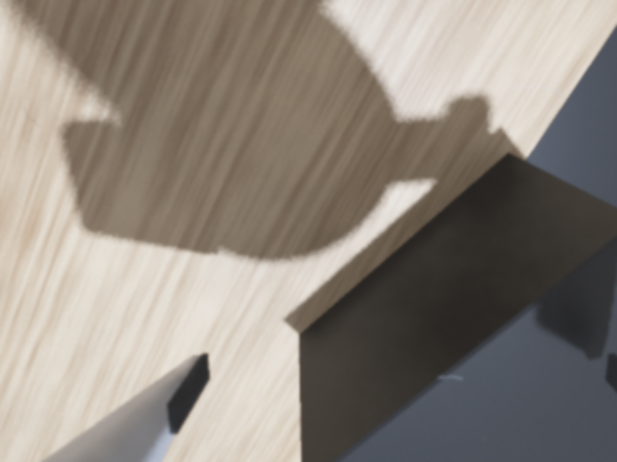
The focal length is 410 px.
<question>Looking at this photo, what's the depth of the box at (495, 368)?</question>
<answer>Approximately 10.2 cm</answer>
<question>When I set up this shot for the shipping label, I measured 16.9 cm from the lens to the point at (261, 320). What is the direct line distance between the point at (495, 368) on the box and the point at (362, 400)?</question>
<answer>Approximately 3.8 cm</answer>
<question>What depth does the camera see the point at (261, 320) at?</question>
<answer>16.9 cm</answer>
